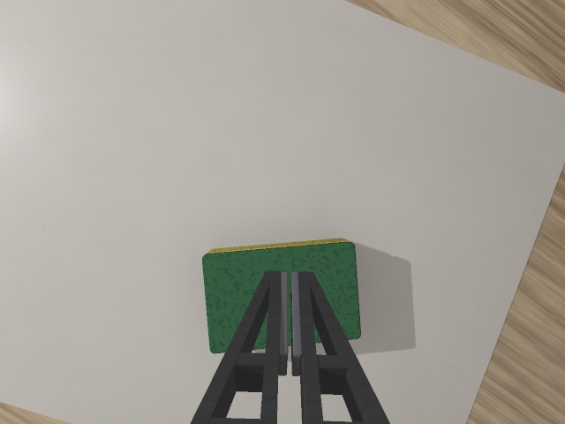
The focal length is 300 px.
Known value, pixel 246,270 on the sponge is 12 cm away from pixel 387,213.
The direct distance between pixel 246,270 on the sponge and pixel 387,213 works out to 12 cm.
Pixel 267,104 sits 23 cm from the camera.
